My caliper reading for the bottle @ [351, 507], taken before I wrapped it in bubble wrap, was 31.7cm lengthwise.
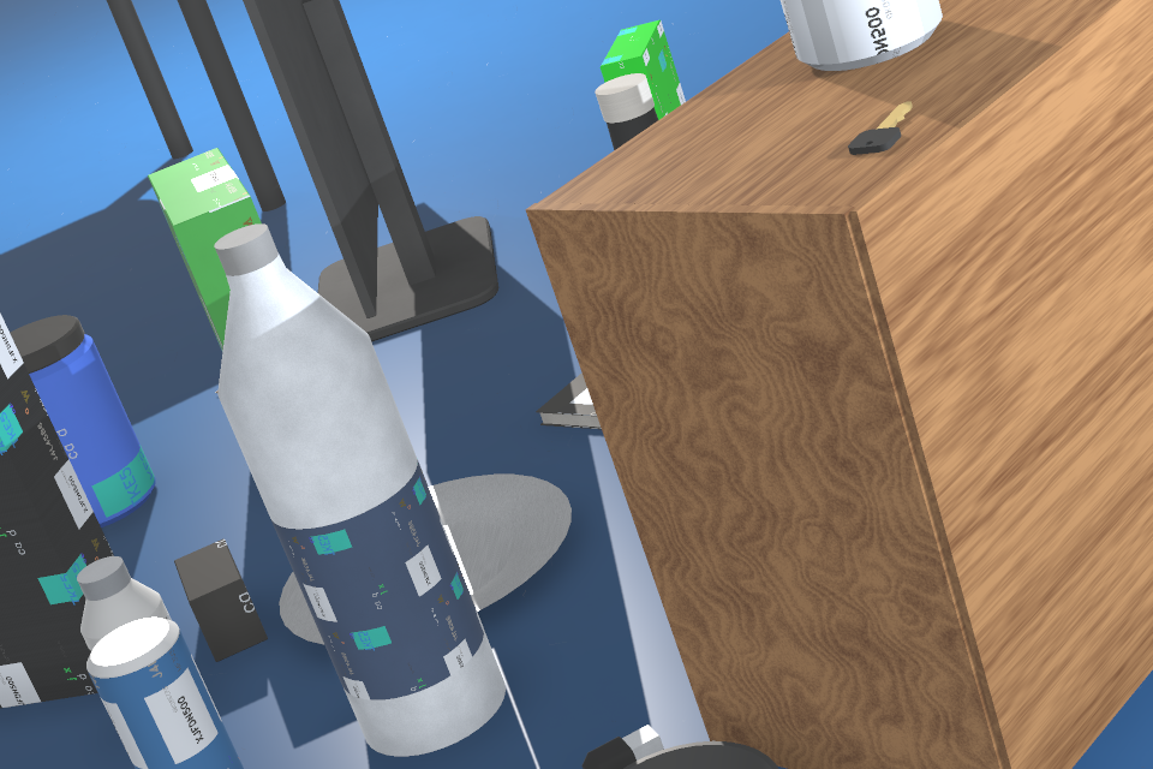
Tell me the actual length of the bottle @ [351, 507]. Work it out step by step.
Real span = 31.7 cm (from the question)
Answer: 31.7 cm
